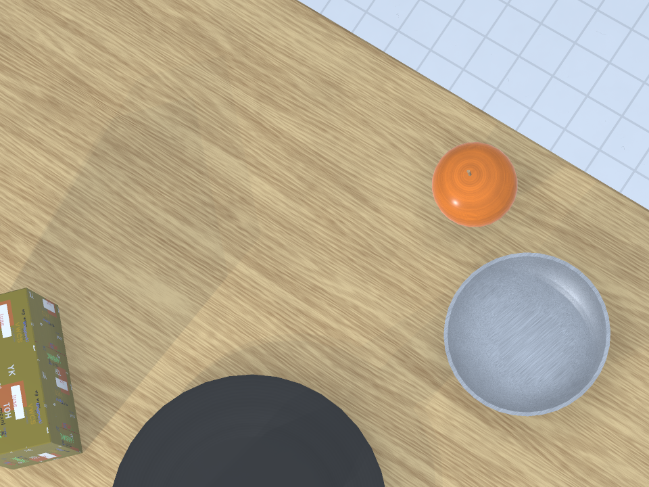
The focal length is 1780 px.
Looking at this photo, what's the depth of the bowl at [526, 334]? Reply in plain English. Approximately 1.44 m.
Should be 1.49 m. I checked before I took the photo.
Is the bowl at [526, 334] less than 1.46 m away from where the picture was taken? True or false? False
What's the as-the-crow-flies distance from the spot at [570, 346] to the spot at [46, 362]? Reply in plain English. I get 0.44 m.
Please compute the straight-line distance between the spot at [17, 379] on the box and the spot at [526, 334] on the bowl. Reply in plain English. 0.43 m
